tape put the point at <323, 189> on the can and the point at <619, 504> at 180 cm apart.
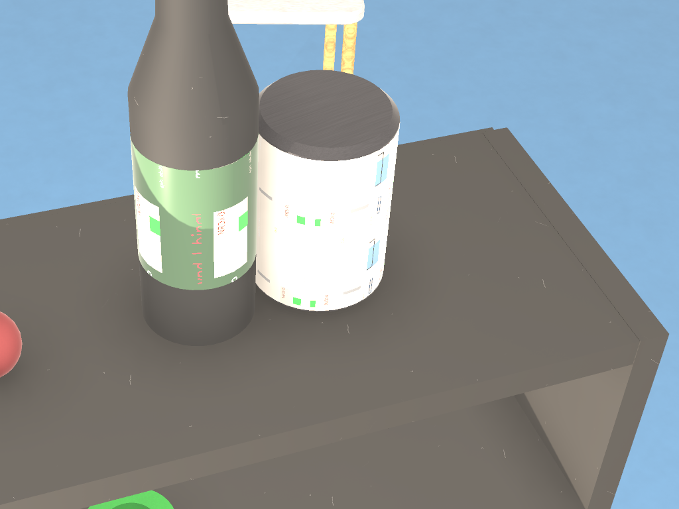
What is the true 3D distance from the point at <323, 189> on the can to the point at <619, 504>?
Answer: 180 cm
